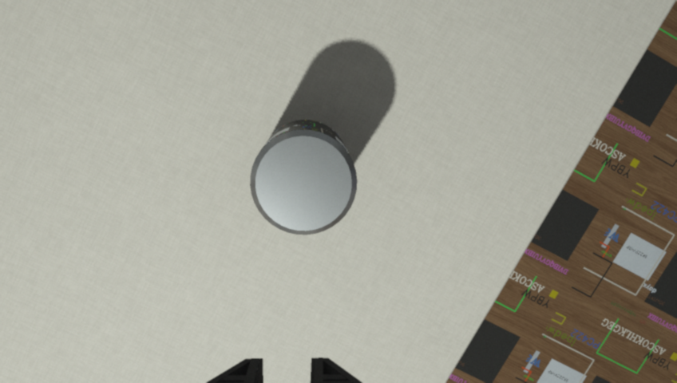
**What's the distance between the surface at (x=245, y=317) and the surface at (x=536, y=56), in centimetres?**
Approximately 34.4 centimeters

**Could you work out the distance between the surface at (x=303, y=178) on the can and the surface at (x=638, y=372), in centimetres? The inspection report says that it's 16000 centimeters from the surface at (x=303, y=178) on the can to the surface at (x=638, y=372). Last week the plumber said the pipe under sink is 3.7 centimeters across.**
About 126 centimeters, going by the photo. Is 16000 centimeters a typo?

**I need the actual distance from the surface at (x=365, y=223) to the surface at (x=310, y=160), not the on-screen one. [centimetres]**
Approximately 14 centimeters

